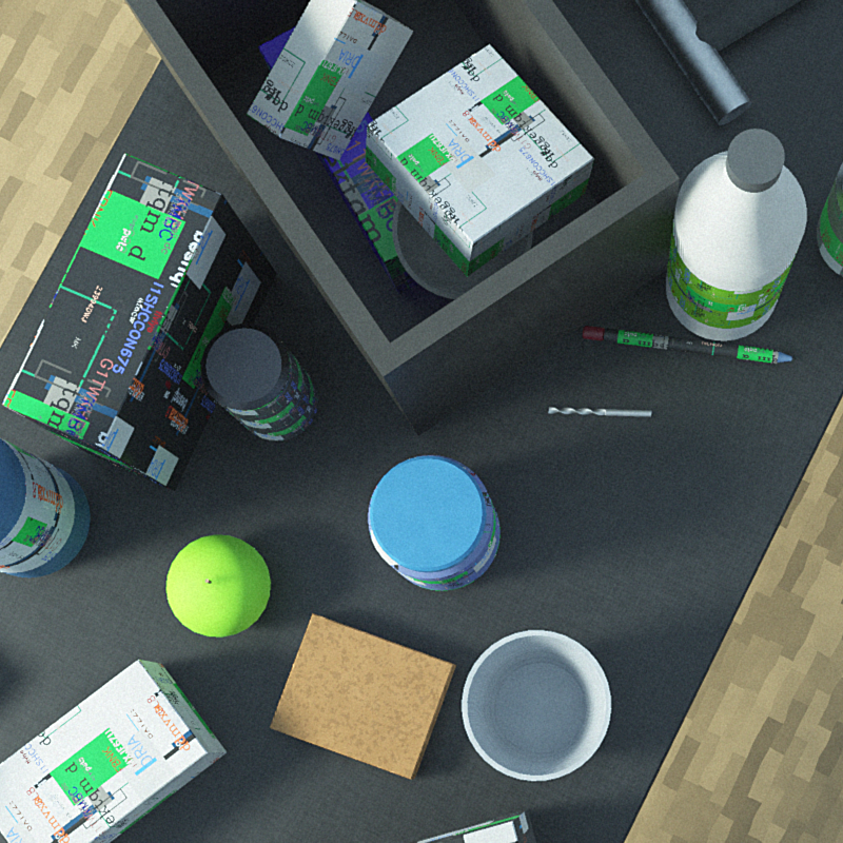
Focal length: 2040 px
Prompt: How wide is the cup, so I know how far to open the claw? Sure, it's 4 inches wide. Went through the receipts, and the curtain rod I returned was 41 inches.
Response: 4 inches

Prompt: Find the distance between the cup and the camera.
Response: Roughly 58 inches

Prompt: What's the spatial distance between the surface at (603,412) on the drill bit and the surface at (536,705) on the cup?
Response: Roughly 9 inches

